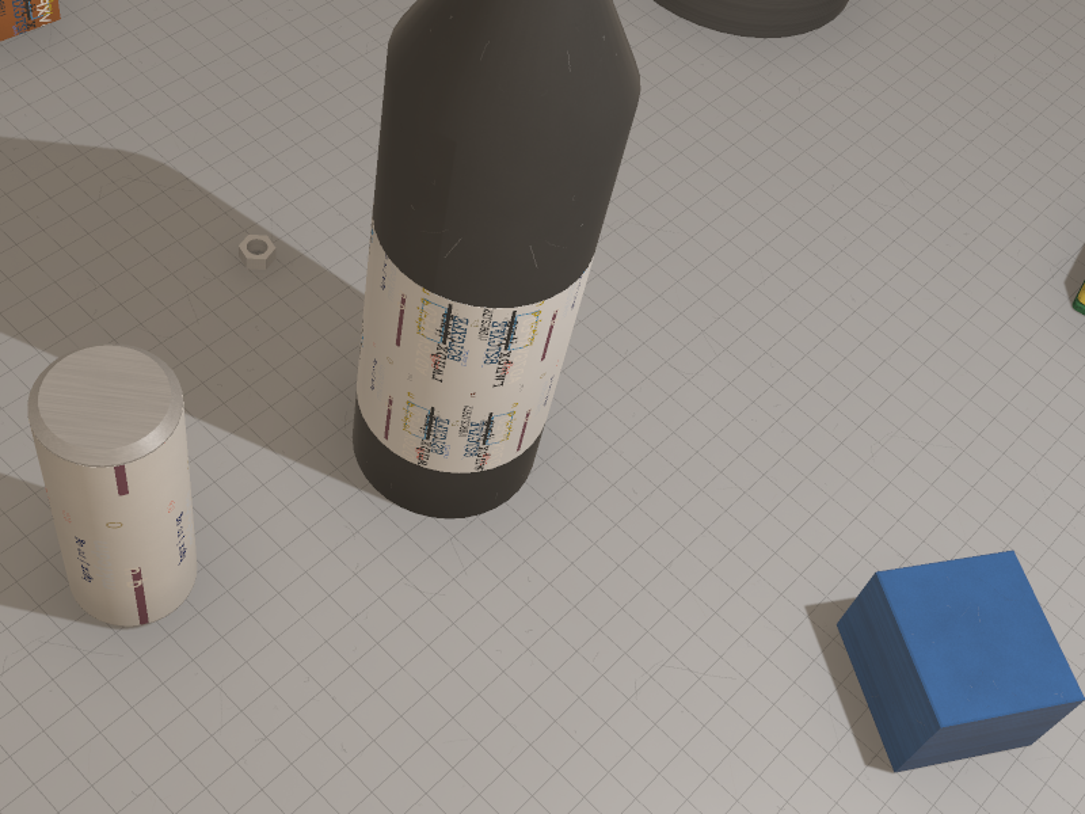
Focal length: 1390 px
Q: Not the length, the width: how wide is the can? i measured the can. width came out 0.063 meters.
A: 0.063 meters
